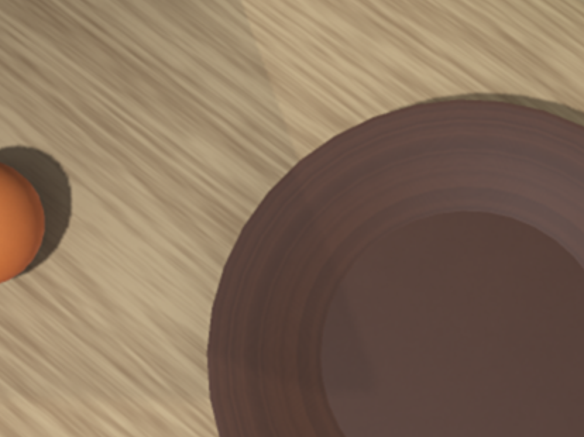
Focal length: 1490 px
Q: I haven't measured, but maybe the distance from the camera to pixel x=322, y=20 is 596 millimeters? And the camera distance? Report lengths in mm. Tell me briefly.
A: Pixel x=322, y=20 has a depth from the camera of 794 millimeters.
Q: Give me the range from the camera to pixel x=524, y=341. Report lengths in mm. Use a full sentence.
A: Relative to the camera, pixel x=524, y=341 sits at a depth of 730 millimeters.
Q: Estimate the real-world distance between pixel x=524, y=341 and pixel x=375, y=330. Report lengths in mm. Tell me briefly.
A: Between pixel x=524, y=341 and pixel x=375, y=330, the distance is 74 millimeters.
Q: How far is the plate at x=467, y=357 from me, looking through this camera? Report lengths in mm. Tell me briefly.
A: The depth at the plate at x=467, y=357 is 733 millimeters.
